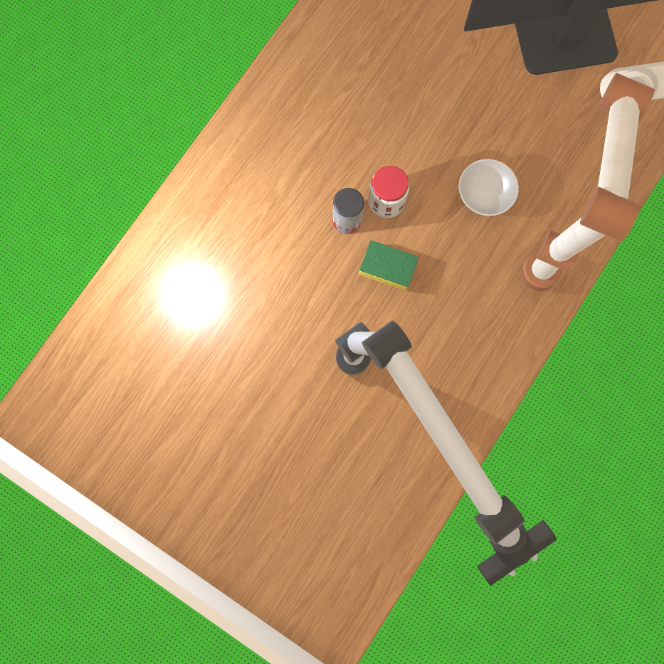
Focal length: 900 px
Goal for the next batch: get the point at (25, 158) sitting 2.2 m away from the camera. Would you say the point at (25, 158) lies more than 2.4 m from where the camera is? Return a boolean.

True

